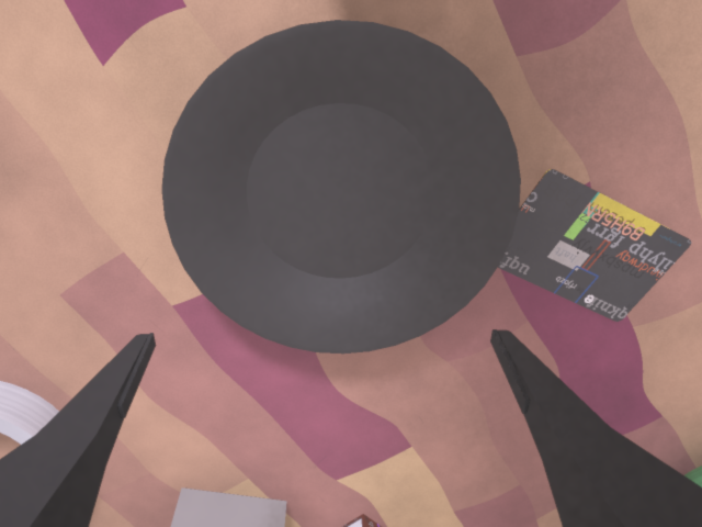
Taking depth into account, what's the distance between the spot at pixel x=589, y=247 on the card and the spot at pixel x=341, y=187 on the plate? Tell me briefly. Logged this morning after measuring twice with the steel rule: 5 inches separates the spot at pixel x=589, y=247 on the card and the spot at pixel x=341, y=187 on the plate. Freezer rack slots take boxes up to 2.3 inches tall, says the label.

Using the given value, 5 inches.

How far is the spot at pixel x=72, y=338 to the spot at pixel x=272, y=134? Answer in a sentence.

I get 6.4 inches.

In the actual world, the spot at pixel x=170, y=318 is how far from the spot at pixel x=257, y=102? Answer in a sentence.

It comes to 5.1 inches.

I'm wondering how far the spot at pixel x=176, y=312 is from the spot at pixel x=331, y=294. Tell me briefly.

3.4 inches

